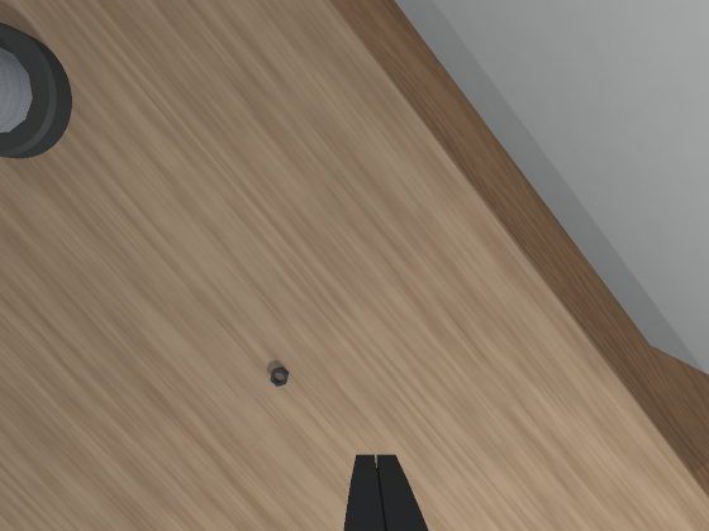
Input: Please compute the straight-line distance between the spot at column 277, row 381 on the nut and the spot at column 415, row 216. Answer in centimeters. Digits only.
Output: 16.7
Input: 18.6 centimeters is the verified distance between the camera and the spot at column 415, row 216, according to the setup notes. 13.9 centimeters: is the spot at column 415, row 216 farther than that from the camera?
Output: yes
